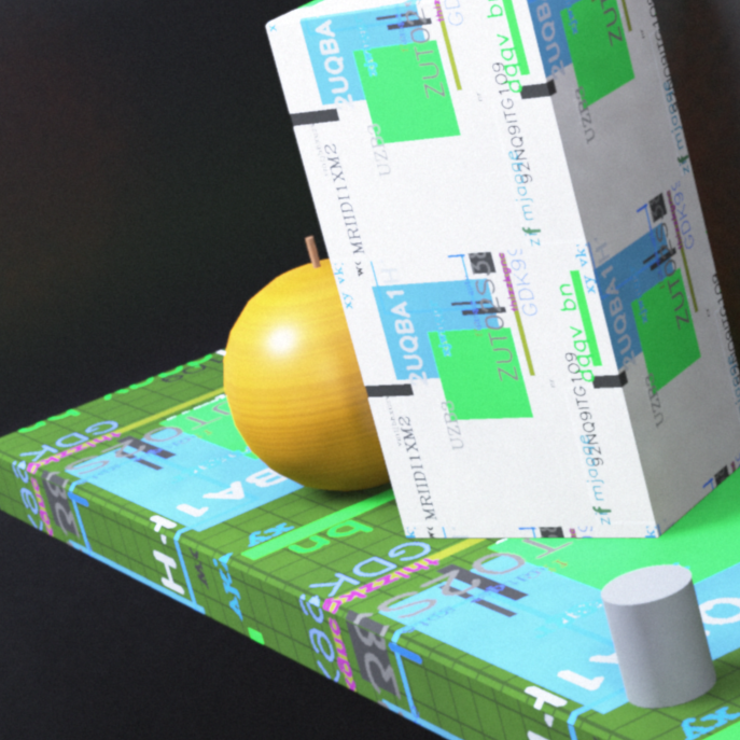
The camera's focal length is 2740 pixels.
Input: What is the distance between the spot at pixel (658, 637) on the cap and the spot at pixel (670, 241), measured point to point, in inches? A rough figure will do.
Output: 7 inches
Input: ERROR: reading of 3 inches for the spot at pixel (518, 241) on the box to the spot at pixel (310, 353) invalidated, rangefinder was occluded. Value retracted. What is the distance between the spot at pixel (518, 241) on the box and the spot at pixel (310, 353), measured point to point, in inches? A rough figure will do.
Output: 4 inches
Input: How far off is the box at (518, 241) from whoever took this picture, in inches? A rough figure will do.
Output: 31 inches
